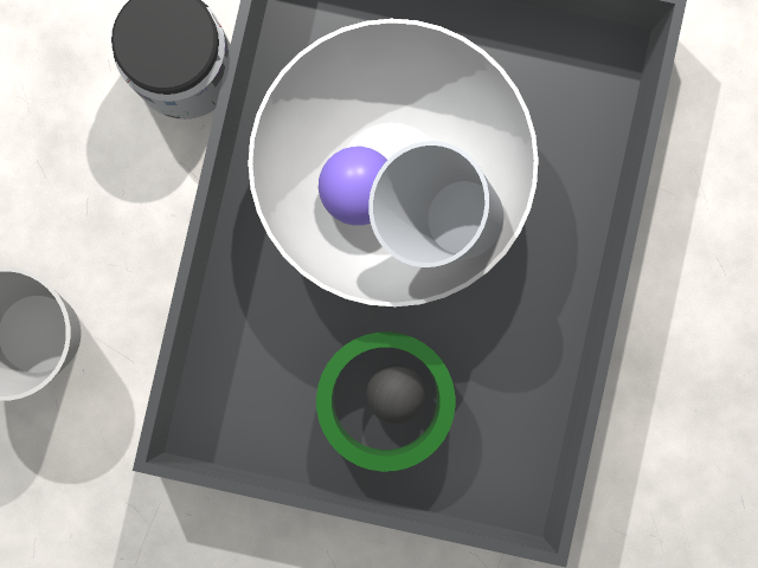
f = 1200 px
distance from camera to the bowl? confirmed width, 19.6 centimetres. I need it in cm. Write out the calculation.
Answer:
Actual span ≈ 19.6 cm (given)
Endpoints: (291, 61), (494, 263)
Span in the image = √((494 − 291)² + (263 − 61)²) = 286 px
Depth = focal length × actual span ÷ span in the image = 1200 × 19.6 ÷ 286 = 82.2 cm
